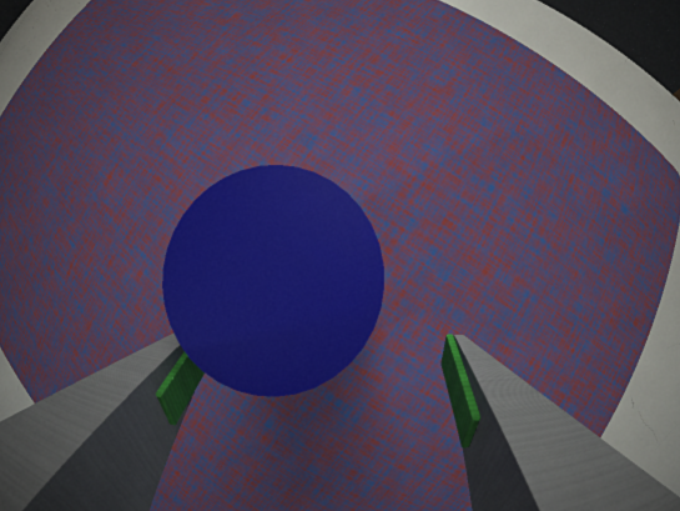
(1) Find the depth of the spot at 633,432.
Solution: Its depth is about 10.4 cm.
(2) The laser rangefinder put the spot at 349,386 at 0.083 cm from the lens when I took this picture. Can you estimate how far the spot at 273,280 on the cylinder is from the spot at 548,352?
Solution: Looks like 11.5 cm.
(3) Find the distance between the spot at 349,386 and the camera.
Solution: I think there's been a mix-up: it looks like 11.8 cm, not 0.083 cm.
